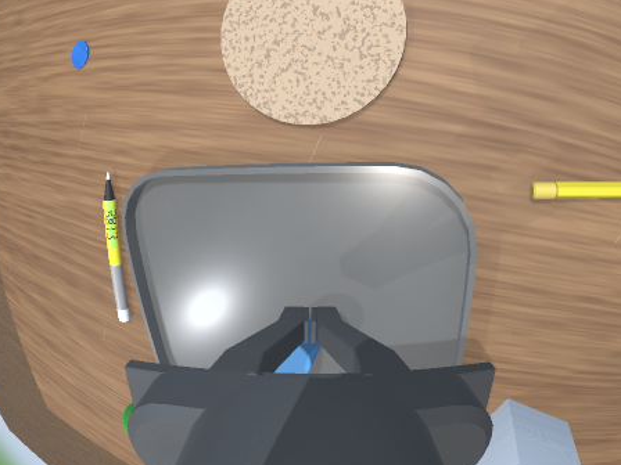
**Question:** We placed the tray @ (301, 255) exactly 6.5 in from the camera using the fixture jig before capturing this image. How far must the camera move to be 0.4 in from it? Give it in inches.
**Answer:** 6.1 in

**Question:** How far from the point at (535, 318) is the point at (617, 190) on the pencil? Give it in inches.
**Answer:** Around 2.7 in

